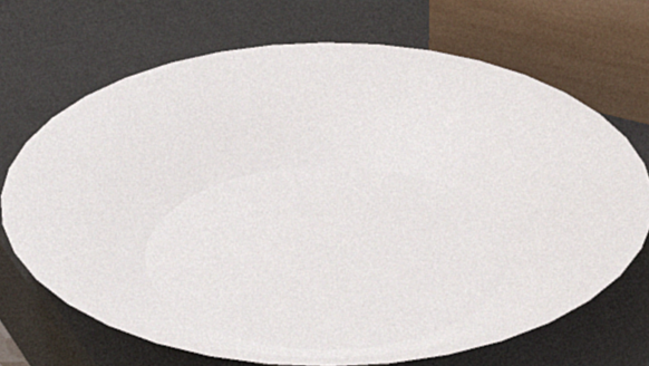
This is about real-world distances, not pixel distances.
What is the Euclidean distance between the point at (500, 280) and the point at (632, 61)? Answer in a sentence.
In the real scene, the point at (500, 280) and the point at (632, 61) are separated by 10.3 cm, point to point.
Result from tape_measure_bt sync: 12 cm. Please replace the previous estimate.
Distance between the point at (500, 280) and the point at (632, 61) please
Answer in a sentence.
Between the point at (500, 280) and the point at (632, 61), the distance is 12 cm.
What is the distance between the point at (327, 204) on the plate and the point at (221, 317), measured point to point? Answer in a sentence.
Taking depth into account, the point at (327, 204) on the plate and the point at (221, 317) are 7.5 cm apart.
